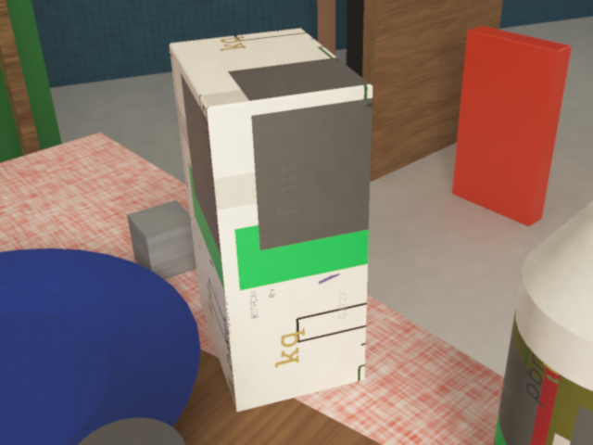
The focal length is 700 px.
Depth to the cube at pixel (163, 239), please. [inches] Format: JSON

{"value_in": 16.9}

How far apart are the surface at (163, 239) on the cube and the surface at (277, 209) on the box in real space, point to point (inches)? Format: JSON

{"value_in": 6.1}

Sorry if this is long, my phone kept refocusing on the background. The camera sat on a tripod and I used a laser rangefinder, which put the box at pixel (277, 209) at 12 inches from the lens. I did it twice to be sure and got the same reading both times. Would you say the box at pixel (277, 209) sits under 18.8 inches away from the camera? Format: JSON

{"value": true}

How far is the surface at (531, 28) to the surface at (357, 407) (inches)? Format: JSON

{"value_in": 168.1}

